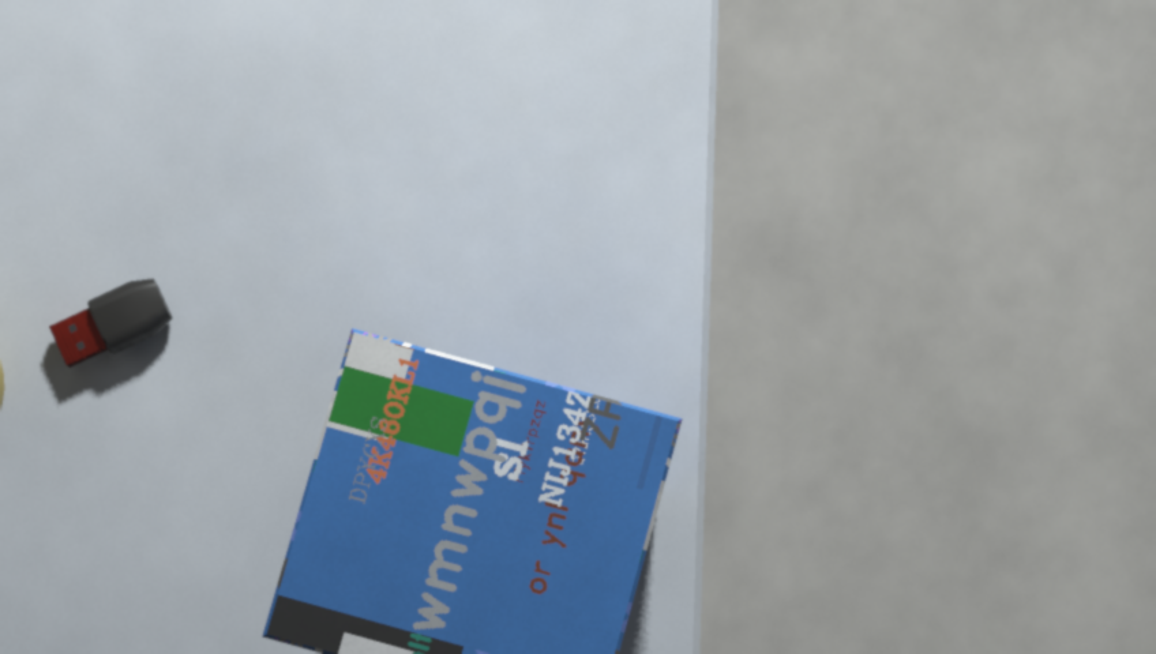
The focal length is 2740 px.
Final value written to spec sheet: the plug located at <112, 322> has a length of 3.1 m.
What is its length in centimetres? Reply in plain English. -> 3.1 m can't be right. It looks like about 3.1 centimetres.
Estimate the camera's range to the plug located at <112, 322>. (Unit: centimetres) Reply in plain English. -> 73.1 centimetres.
